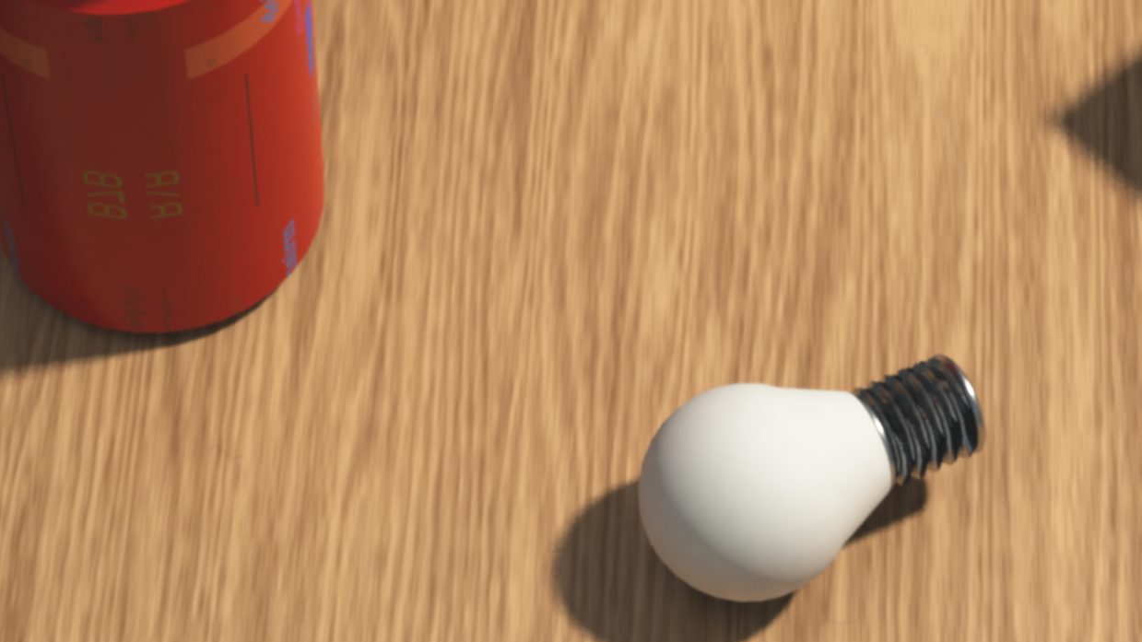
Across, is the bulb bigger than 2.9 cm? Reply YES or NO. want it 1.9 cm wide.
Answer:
YES
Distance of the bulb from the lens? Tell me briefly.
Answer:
Seen from the camera, the bulb lies at a depth of 94.4 cm.
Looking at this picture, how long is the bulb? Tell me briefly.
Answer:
The true length of the bulb, not its pixel size, is 7.7 cm.
